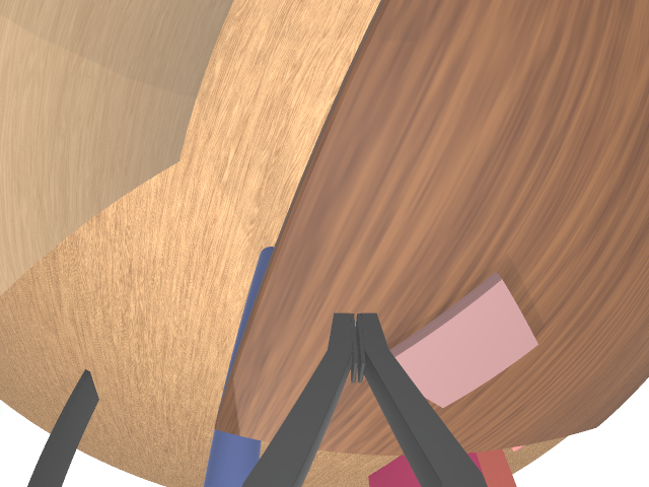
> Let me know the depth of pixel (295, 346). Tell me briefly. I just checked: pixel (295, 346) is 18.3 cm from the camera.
Based on your figure, 18.3 cm.
